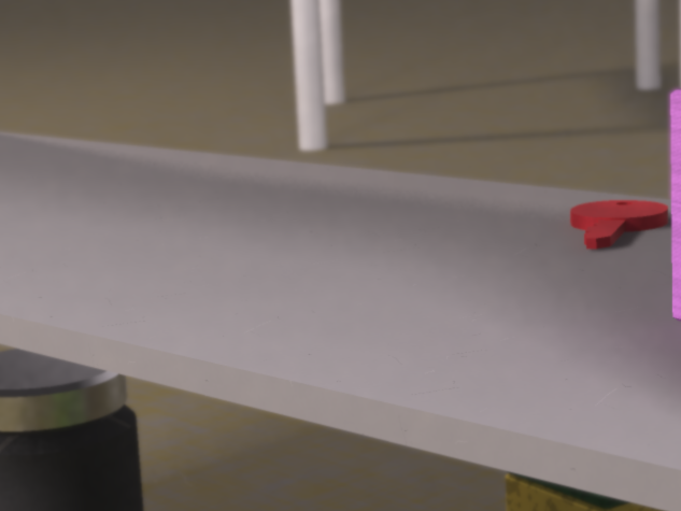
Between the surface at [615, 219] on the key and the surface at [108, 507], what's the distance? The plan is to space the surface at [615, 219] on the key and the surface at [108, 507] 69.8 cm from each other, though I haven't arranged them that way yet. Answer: 21.5 cm
